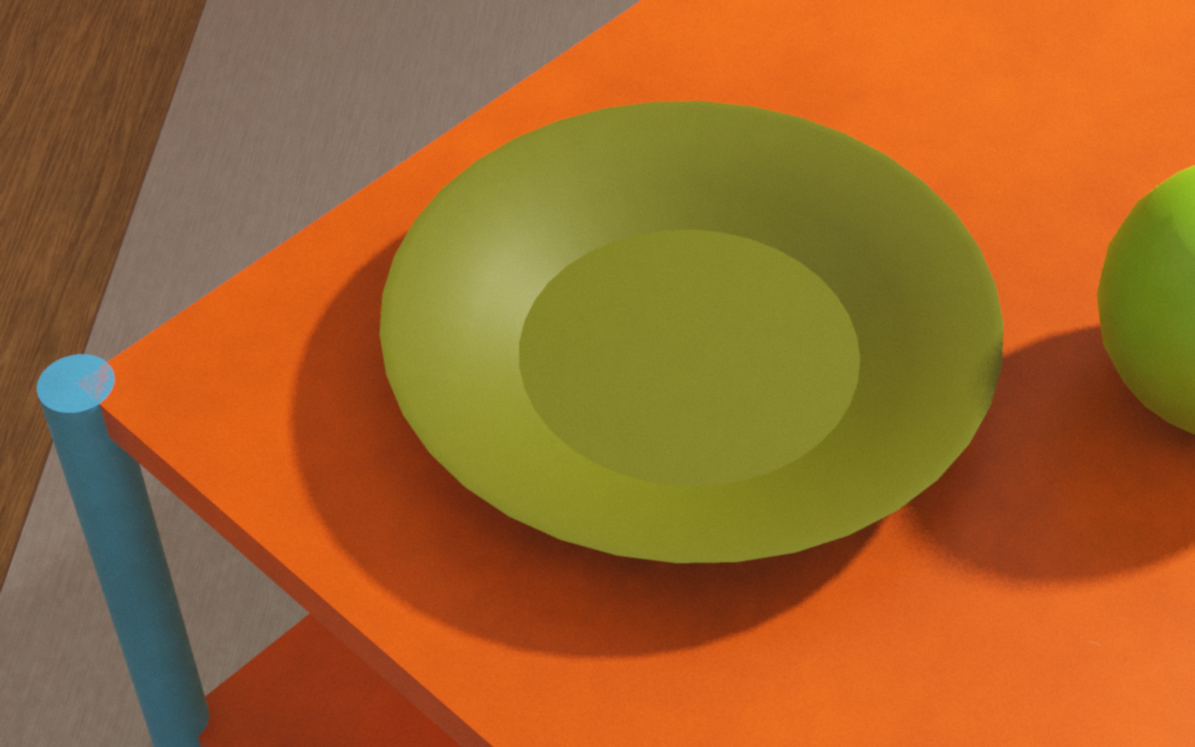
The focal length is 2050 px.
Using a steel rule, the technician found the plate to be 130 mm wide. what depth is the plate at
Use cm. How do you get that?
True size ≈ 13.0 cm (from the question)
Edge pixels: (380, 331), (1003, 331)
Size in the image = 1003 − 380 = 623 px
Depth = focal length × true size ÷ size in the image = 2050 × 13.0 ÷ 623 = 42.8 cm
